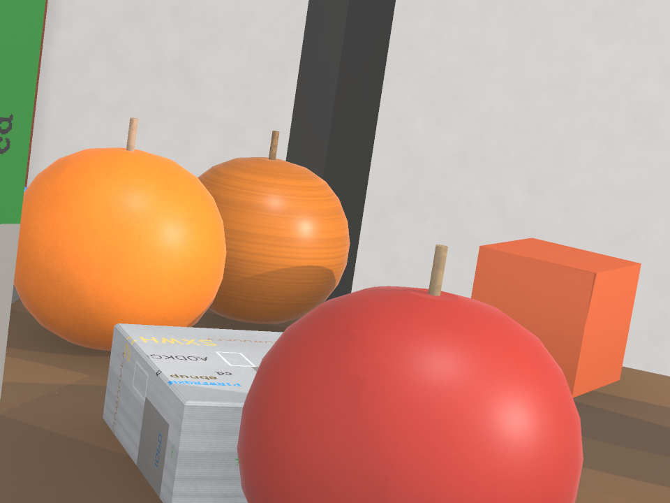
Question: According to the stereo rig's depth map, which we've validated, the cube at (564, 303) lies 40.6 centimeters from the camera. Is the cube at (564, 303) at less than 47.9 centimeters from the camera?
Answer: Yep

